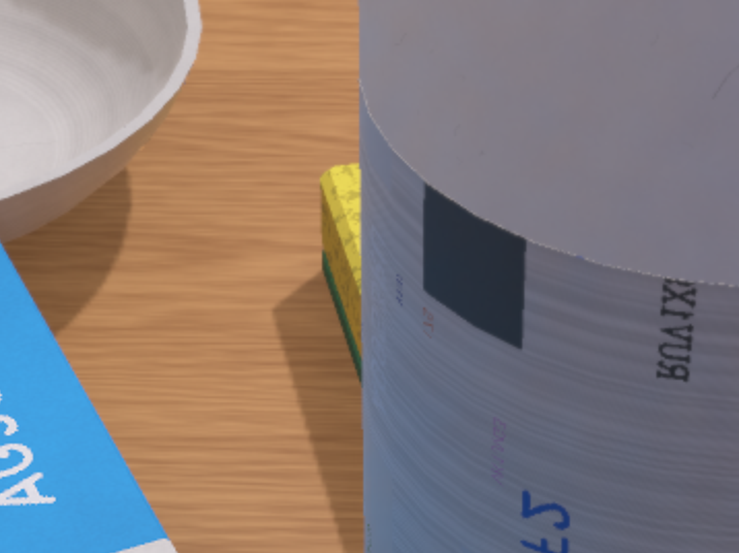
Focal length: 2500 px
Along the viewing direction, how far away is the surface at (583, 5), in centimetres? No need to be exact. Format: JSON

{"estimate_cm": 24}

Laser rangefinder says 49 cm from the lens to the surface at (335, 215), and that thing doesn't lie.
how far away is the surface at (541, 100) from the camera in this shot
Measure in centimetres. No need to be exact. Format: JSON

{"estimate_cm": 24}

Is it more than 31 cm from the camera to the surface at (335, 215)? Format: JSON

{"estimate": true}

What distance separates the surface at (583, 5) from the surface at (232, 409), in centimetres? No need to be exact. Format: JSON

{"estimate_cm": 25}

